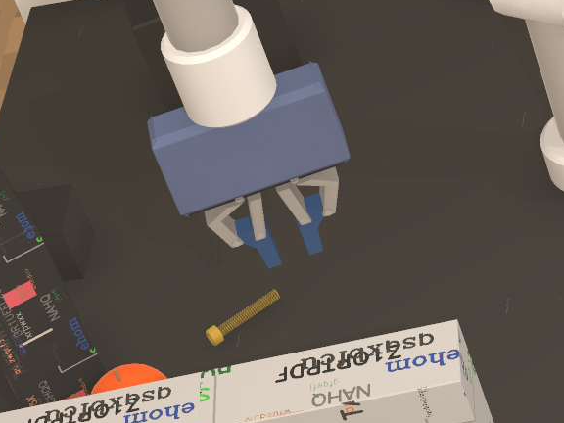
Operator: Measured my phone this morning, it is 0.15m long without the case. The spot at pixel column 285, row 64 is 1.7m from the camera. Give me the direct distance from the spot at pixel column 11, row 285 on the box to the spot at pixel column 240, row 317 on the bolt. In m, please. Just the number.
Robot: 0.15
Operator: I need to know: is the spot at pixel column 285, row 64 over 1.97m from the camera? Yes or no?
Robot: no
